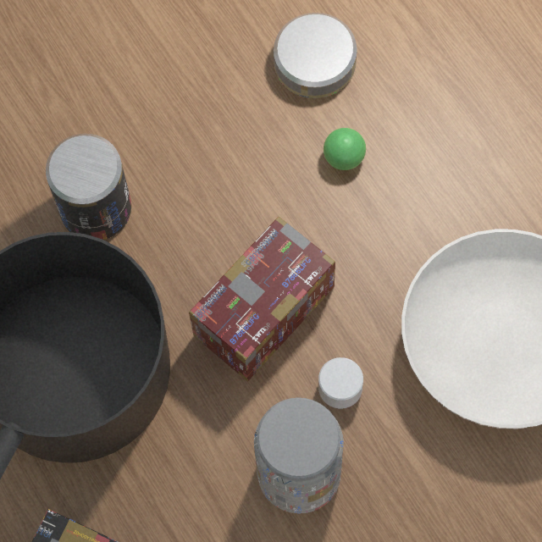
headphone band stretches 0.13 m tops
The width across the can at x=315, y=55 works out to 0.08 m.
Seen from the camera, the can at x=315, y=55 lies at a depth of 1.74 m.
